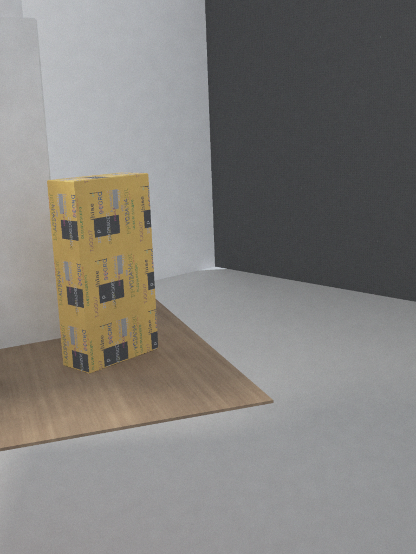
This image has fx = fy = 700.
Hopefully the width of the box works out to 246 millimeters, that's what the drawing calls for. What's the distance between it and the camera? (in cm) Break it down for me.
True size ≈ 9.7 cm
Edge pixels: (55, 277), (153, 268)
Size in the image = √((153 - 55)² + (277 - 268)²) = 98 px
Depth = focal length · true size / size in the image = 700 · 9.7 / 98 = 69.3 cm
